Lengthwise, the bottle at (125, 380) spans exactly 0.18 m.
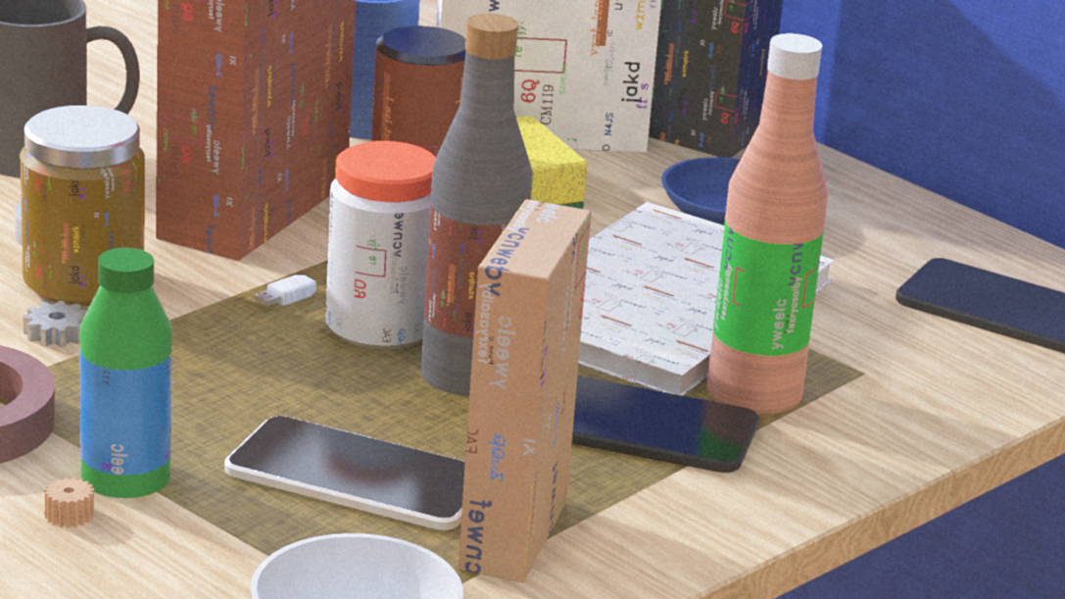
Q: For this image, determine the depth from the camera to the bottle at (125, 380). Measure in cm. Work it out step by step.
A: Real span = 18.0 cm (your figure)
Edges: (126, 248), (126, 497)
Span in pixels = 497 − 248 = 249 px
Focal length ≈ 2730 px
Distance from the camera = focal length × real span ÷ span in pixels = 2730 × 18.0 ÷ 249 = 197.3 cm
